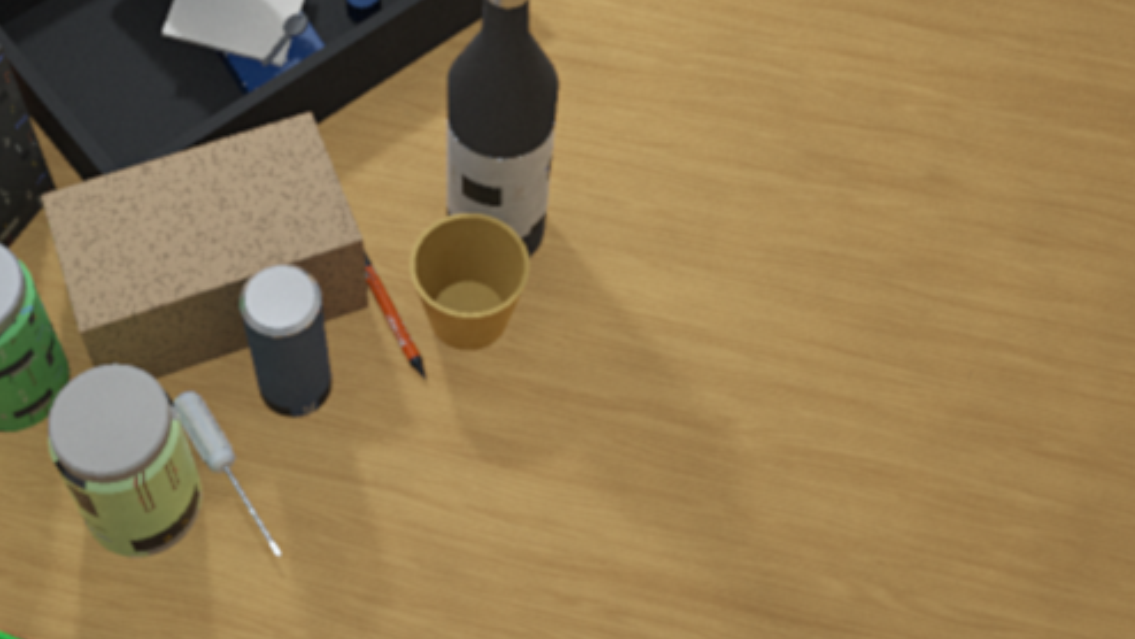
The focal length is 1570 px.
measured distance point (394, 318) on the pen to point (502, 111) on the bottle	21 centimeters.
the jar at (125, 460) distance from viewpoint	95 centimeters.
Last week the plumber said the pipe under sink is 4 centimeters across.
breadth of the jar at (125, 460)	8 centimeters.
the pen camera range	115 centimeters.
